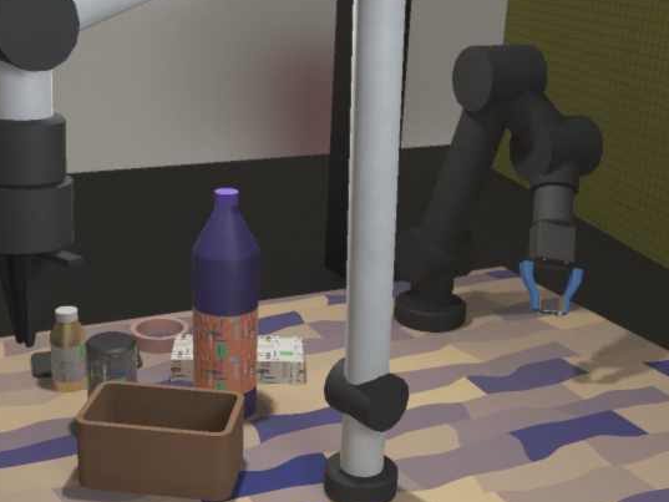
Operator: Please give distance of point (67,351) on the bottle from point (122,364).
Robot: A string stretched from point (67,351) on the bottle to point (122,364) would measure 15.3 cm.
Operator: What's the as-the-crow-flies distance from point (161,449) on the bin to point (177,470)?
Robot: Measured point to point, point (161,449) on the bin and point (177,470) are 3.2 cm apart.
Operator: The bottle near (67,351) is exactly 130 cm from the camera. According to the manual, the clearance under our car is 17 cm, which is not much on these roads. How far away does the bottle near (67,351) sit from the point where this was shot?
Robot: The camera is separated from the bottle near (67,351) by 130 cm.
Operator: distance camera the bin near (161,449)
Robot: The distance between the lens and the bin near (161,449) is 107 cm.
